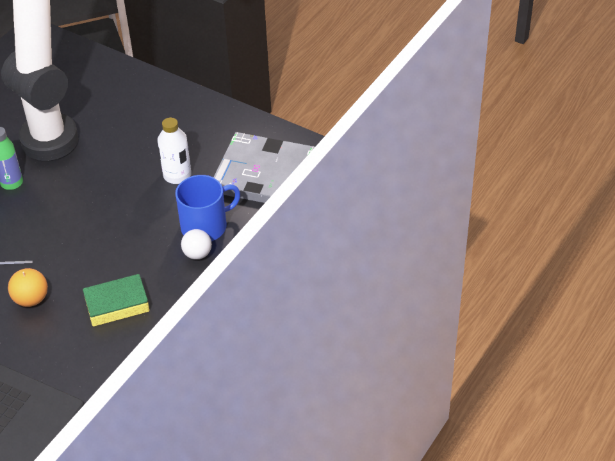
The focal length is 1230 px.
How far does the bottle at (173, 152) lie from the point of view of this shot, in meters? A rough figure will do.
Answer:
approximately 2.4 m
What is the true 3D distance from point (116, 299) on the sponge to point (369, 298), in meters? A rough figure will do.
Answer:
approximately 0.5 m
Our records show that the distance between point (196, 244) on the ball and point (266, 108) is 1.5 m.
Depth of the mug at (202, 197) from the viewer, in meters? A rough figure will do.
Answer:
approximately 2.4 m
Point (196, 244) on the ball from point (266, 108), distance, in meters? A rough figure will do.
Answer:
1.5 m
